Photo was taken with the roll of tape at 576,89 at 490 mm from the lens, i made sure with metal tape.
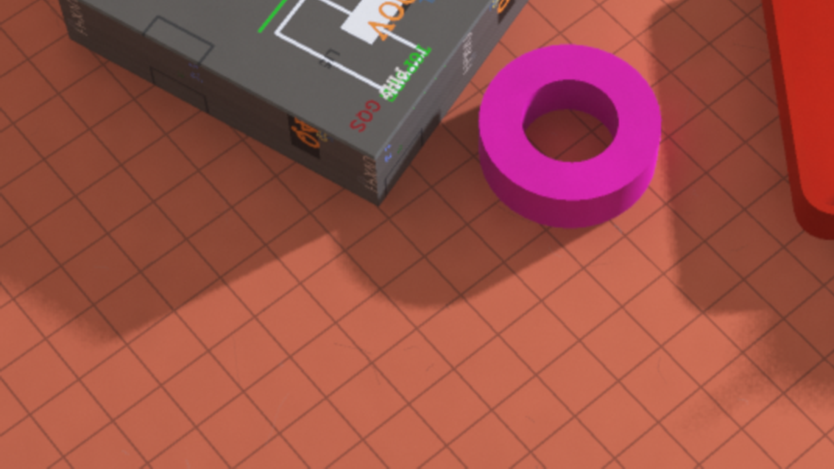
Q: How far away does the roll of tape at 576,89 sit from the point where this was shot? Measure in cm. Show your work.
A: Depth ≈ 49.0 cm (your figure)
No estimate is needed, so the answer is 49.0 cm.
